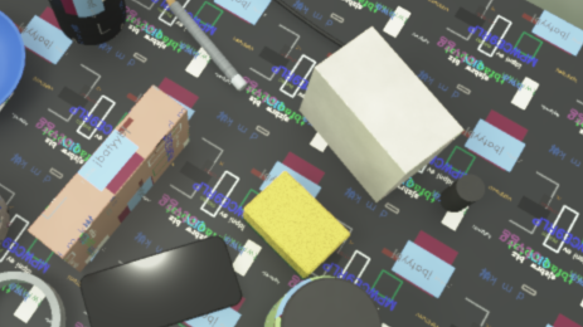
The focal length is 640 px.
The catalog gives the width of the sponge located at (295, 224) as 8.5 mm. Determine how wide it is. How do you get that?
8.5 mm can't be right, so I'll go by the picture.
Depth ≈ 59.9 cm
Opposite edges: (262, 192), (326, 256)
Size in the image = √((326 − 262)² + (256 − 192)²) = 91 px
Actual size = depth × size in the image ÷ focal length = 59.9 × 91 ÷ 640 = 8.5 cm
